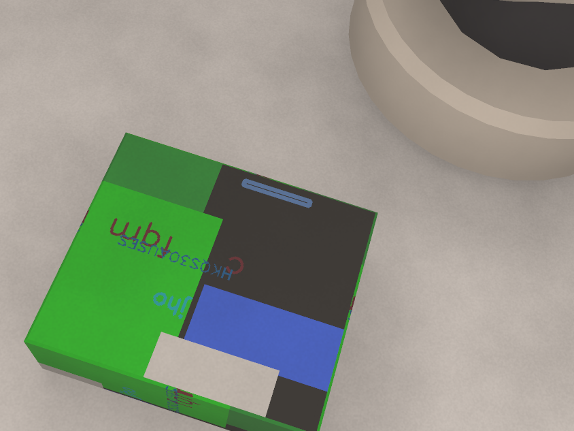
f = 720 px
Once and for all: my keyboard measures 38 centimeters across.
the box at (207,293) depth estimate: 19.7 centimeters
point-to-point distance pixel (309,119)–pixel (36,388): 12.8 centimeters
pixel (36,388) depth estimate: 20.8 centimeters
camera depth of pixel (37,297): 22 centimeters
